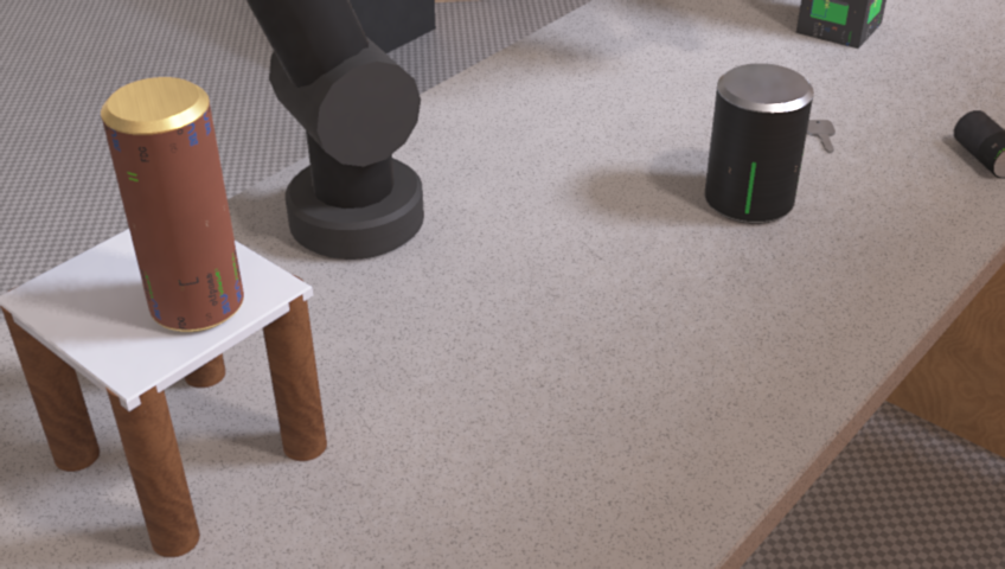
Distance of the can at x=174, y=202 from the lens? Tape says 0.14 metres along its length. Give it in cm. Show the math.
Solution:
Real size = 14.0 cm (your figure)
Endpoints: (147, 78), (209, 329)
Size in pixels = √((209 − 147)² + (329 − 78)²) = 259 px
Focal length ≈ 1190 px
Distance = focal length × real size / size in pixels = 1190 × 14.0 / 259 = 64.3 cm
